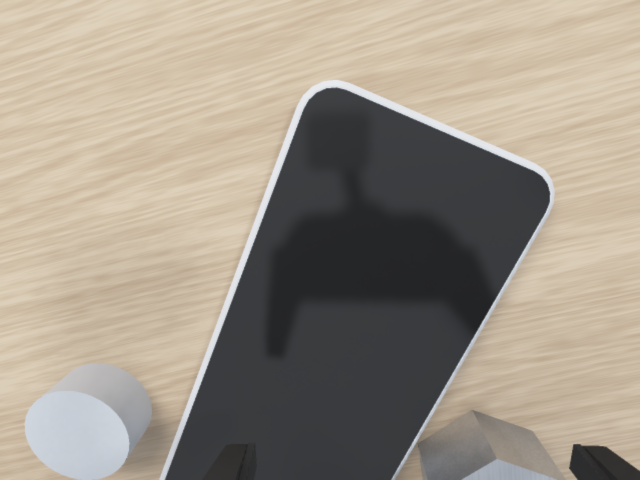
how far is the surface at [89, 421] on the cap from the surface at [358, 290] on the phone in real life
around 9.2 centimetres

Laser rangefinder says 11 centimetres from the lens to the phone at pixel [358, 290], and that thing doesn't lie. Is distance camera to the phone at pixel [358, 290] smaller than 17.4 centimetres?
yep

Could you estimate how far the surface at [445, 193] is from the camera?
around 10.2 centimetres

